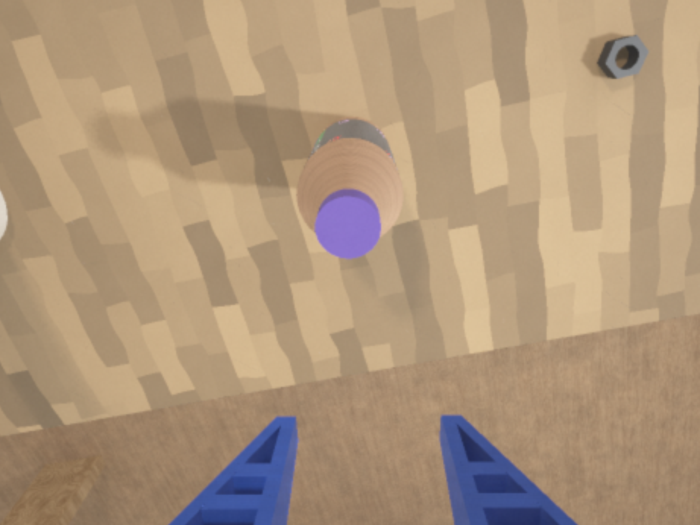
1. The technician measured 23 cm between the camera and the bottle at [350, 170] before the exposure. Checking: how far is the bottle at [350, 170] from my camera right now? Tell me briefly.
23 cm, as you mentioned.
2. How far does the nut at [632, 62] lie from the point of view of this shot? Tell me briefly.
The camera is 32.3 cm from the nut at [632, 62].
